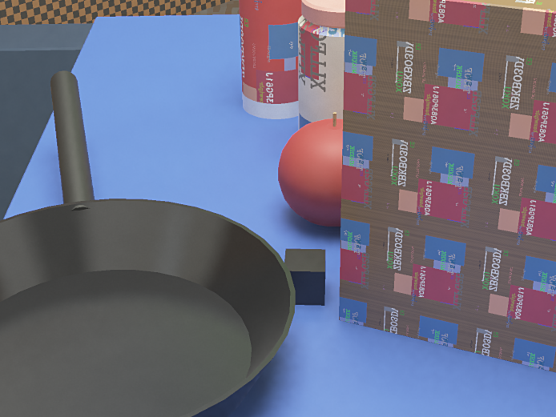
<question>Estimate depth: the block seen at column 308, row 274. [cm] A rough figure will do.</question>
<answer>64 centimetres.</answer>
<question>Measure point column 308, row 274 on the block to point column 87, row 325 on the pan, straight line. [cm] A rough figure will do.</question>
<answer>14 centimetres.</answer>
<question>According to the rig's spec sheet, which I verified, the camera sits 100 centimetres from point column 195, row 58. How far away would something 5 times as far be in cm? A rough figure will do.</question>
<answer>500 centimetres.</answer>
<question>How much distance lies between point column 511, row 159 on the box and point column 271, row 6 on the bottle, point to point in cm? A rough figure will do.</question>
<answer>36 centimetres.</answer>
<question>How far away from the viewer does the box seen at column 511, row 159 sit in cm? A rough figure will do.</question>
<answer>52 centimetres.</answer>
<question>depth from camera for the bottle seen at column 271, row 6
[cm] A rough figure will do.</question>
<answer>82 centimetres.</answer>
